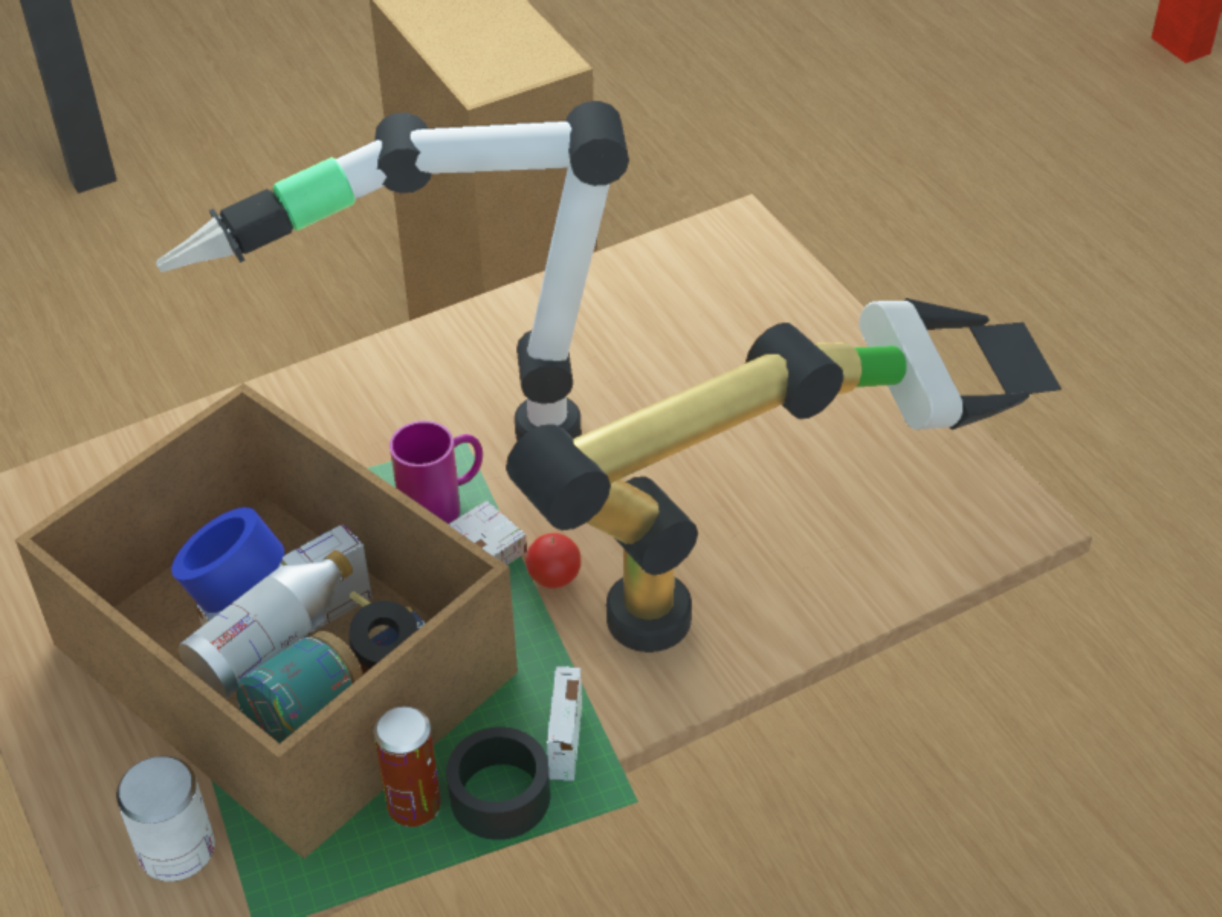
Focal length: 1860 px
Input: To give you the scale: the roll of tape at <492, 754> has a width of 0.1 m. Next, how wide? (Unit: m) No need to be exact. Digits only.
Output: 0.1
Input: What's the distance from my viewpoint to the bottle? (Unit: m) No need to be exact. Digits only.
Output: 1.8
